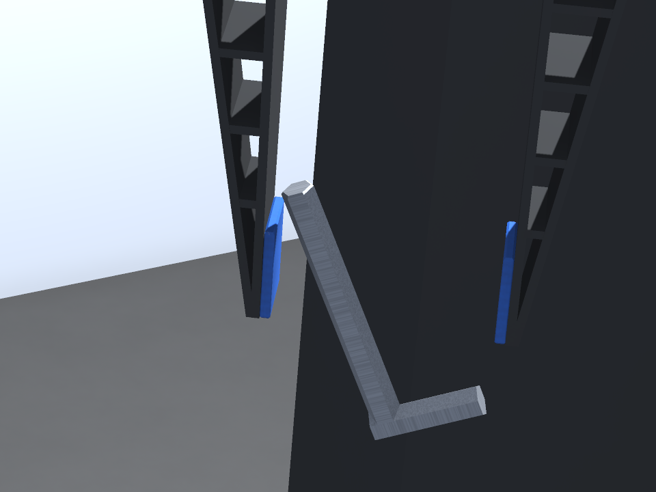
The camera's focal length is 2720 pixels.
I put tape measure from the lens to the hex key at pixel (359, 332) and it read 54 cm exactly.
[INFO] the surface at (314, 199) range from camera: 53 cm
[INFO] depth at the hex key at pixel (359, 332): 54 cm
